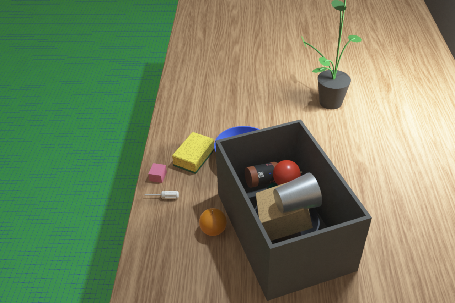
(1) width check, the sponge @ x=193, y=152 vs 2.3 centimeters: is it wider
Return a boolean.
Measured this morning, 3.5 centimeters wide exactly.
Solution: True
